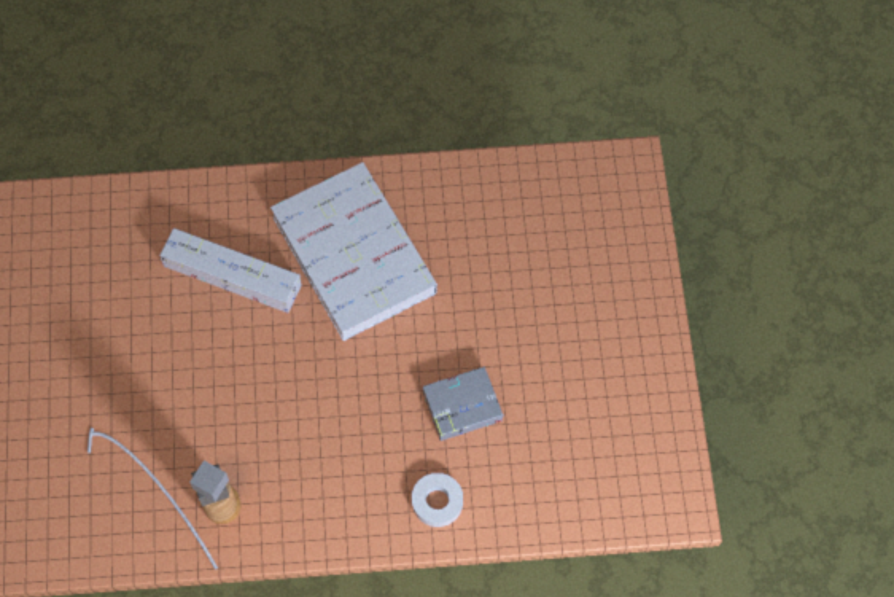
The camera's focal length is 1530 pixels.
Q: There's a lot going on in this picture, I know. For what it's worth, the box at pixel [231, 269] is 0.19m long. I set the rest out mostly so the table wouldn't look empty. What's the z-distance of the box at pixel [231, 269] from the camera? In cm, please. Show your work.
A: Real size ≈ 19.0 cm (from the question)
Endpoints: (166, 246), (297, 295)
Size in pixels = sqrt((297 - 166)^2 + (295 - 246)^2) = 140 px
Depth = focal length * real size / size in pixels = 1530 * 19.0 / 140 = 207.6 cm
